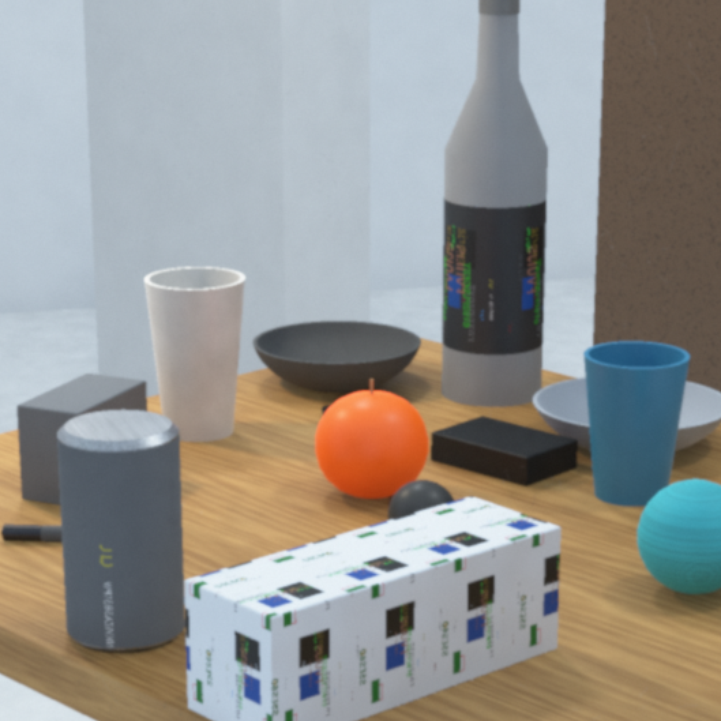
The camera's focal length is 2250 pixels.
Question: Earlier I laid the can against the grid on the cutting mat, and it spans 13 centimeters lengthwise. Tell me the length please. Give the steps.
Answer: Actual size = 13.0 cm, as given
There's nothing to calculate: the length is 13.0 cm.
